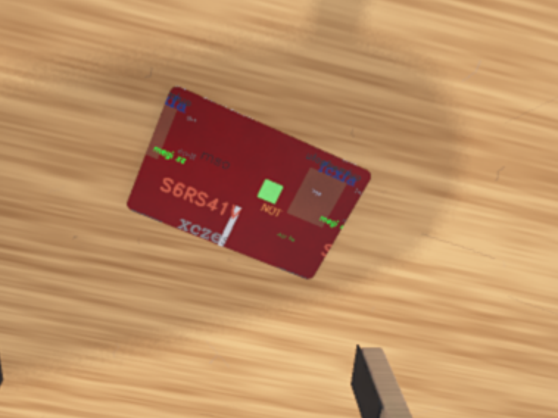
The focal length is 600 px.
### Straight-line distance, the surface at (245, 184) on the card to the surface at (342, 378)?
~111 mm

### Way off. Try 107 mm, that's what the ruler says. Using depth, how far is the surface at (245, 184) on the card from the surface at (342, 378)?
107 mm

